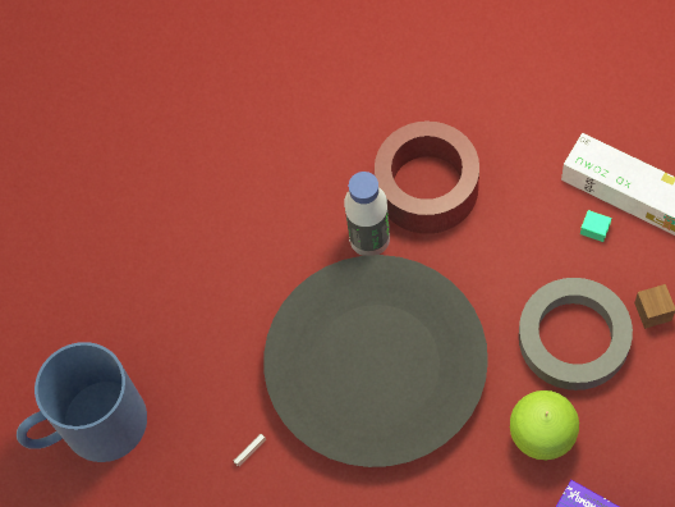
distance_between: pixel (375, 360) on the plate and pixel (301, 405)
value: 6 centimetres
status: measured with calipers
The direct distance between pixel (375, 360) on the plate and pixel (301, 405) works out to 6 centimetres.
